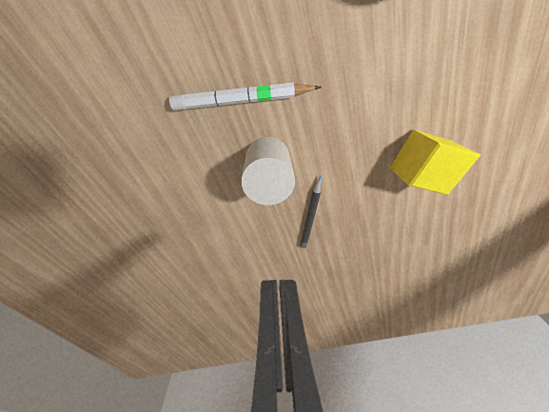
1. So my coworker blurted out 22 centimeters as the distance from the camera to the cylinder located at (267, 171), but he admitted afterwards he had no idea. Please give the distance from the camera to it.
16 centimeters.
